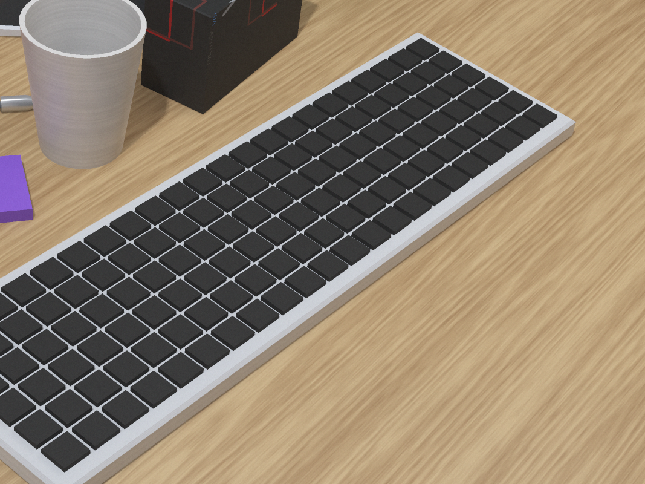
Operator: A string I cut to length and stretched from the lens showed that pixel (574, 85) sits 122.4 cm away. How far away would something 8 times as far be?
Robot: That comes to 979.2 cm.
